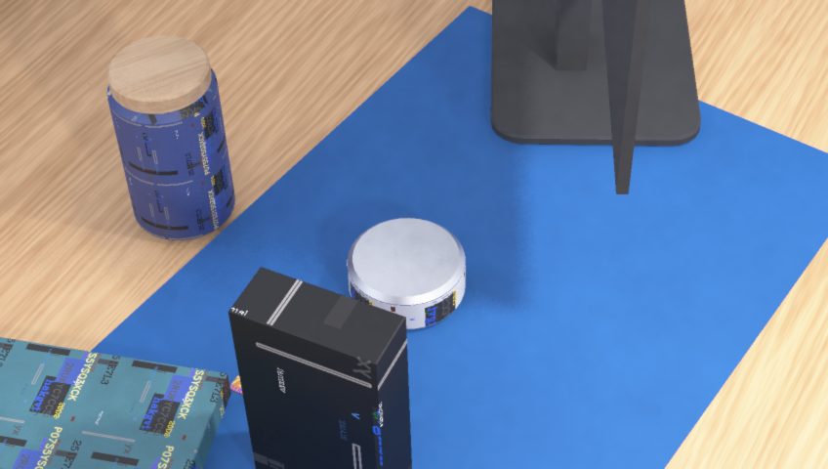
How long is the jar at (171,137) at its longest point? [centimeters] 15.5 centimetres.
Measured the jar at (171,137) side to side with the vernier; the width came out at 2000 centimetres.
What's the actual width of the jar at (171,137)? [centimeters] That 2000 centimetres doesn't fit this picture. I'd estimate 7.7 centimetres.
